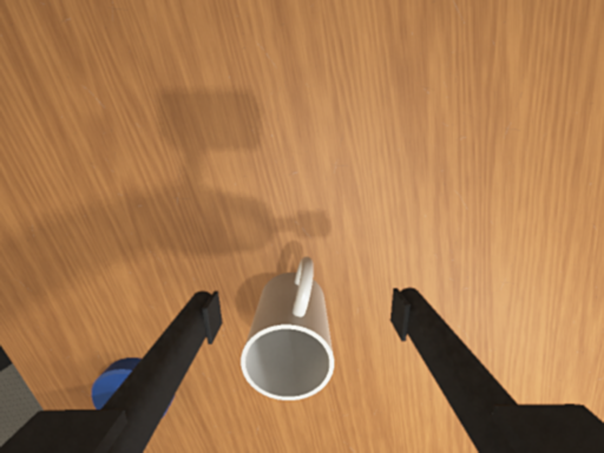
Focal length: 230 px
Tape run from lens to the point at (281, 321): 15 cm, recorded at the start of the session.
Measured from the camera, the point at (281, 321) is 15 cm away.
